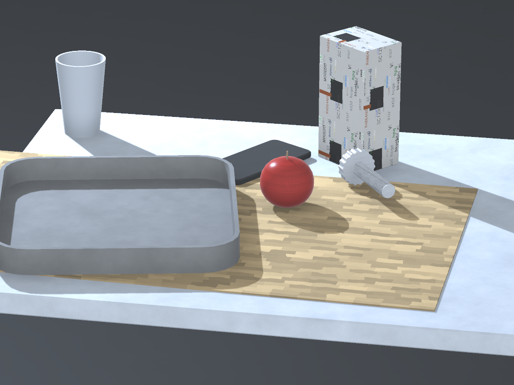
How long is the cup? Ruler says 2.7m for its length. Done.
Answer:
Roughly 0.12m. The 2.7m figure must have the wrong number or unit.
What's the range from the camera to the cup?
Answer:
Roughly 3.57m
